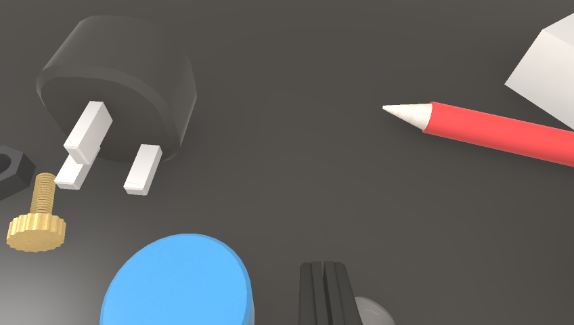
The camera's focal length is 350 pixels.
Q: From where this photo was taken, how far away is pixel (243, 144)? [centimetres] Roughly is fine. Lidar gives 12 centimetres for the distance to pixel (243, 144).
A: 12 centimetres
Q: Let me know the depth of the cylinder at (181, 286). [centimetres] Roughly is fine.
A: About 7 centimetres
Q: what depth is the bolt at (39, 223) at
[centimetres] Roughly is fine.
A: About 9 centimetres
